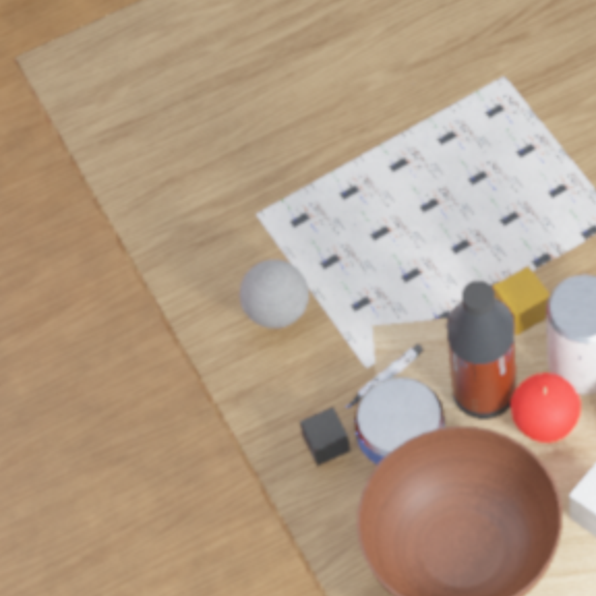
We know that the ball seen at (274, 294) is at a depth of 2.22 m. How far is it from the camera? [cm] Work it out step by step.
Distance from the camera ~ 222.0 cm, as given
Answer: 222.0 cm
